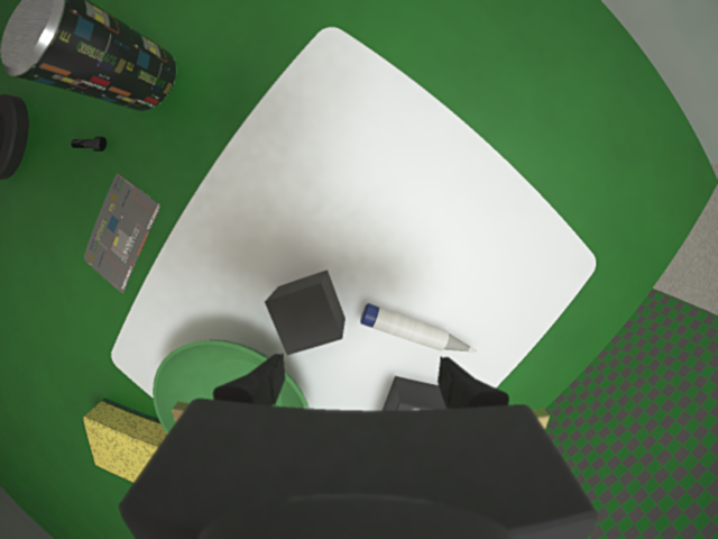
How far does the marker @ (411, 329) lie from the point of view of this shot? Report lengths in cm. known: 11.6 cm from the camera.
11.6 cm

